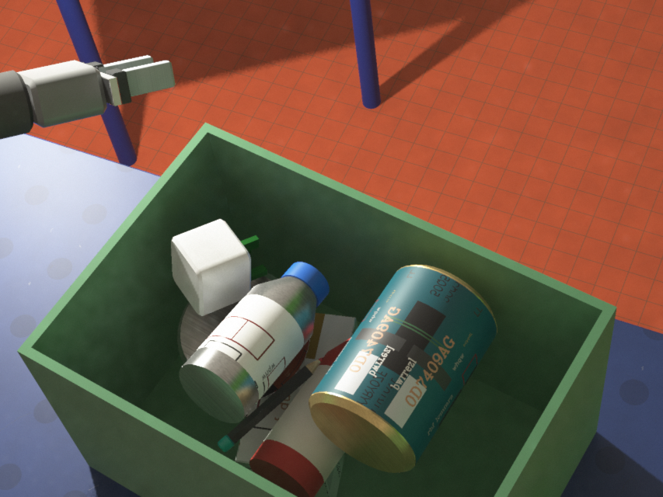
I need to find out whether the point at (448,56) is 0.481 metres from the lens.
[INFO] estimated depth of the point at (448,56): 2.004 metres
